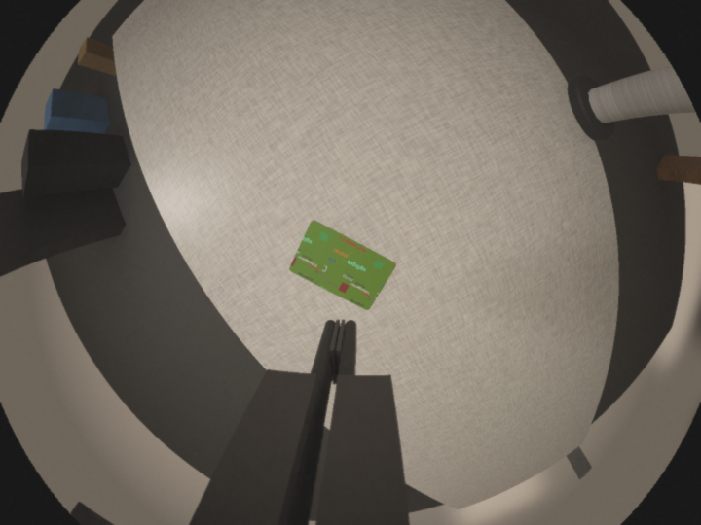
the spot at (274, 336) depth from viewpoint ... 23.9 cm
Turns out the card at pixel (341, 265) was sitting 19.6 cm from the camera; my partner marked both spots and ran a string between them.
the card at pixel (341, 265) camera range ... 19.6 cm
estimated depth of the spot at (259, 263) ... 20.1 cm
